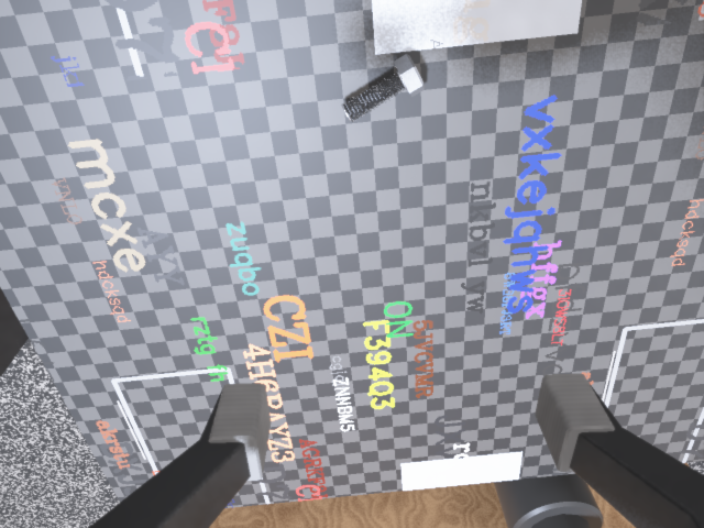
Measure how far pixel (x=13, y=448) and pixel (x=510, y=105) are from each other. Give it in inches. Estimated: 63 inches.
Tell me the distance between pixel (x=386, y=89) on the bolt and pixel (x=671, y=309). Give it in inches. Close to 11 inches.
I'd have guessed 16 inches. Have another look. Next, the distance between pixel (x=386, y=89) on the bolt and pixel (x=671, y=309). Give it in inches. It's about 11 inches.
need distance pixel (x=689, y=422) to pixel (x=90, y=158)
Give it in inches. Roughly 20 inches.
